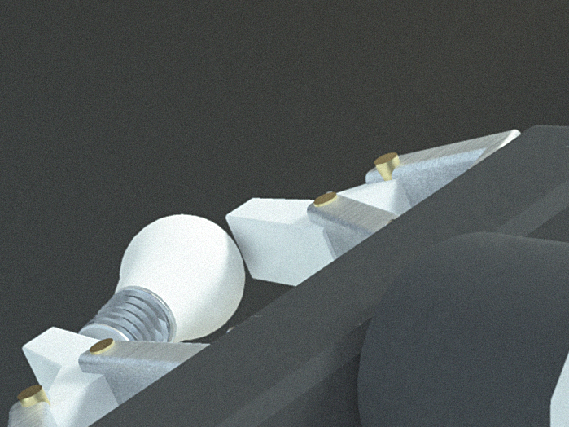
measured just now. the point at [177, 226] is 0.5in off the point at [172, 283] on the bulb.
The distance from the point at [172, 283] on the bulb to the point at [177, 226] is 0.5in.
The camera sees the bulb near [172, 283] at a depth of 14.3in.
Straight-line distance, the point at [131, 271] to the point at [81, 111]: 43.6in.
